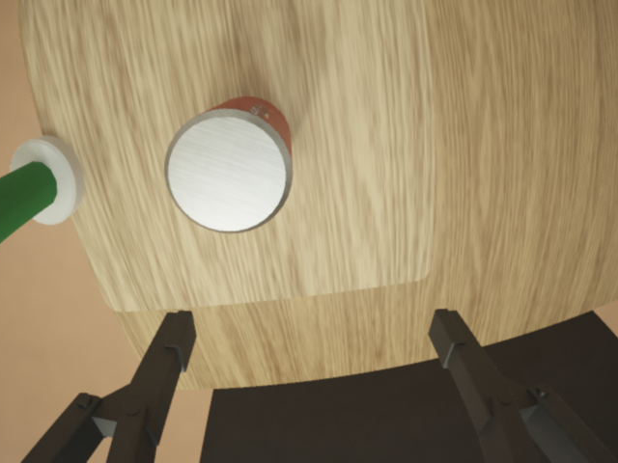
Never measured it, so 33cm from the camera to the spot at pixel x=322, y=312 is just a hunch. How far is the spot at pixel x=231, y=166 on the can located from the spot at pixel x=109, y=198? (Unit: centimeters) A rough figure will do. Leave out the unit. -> 19
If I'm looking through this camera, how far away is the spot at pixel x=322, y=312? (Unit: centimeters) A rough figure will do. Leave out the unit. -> 37
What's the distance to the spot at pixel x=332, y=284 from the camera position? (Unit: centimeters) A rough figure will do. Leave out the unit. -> 35
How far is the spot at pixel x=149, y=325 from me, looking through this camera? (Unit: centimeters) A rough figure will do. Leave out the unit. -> 37
